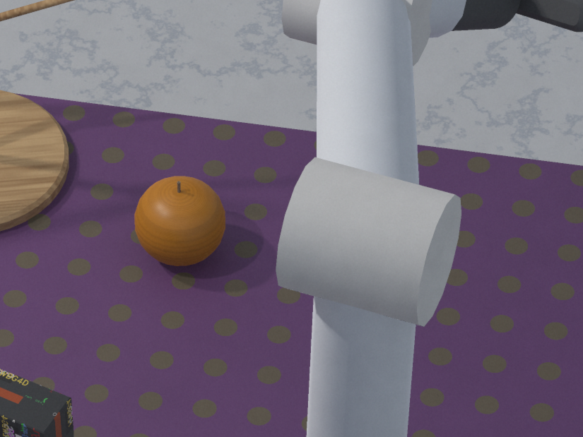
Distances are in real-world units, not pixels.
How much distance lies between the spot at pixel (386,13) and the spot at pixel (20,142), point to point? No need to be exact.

0.6m.

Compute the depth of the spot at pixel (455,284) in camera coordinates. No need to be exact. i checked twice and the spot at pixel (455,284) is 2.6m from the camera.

2.6m.

